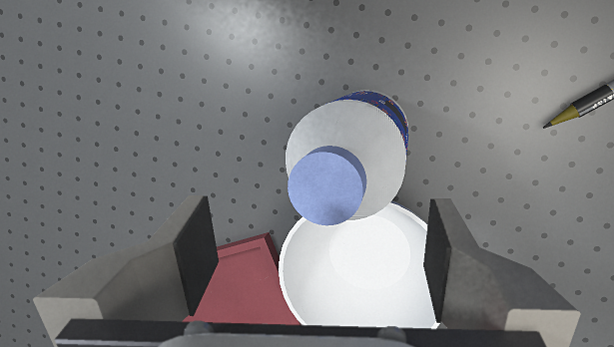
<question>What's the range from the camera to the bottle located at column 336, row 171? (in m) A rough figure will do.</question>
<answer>Its depth is about 0.16 metres.</answer>
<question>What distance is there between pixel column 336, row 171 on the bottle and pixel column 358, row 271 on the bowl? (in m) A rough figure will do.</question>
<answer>Estimated: 0.19 metres.</answer>
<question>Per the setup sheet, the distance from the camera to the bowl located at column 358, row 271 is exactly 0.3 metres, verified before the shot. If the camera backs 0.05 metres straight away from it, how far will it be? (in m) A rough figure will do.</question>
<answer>That would be 0.35 metres.</answer>
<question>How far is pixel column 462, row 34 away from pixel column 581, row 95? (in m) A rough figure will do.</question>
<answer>0.08 metres</answer>
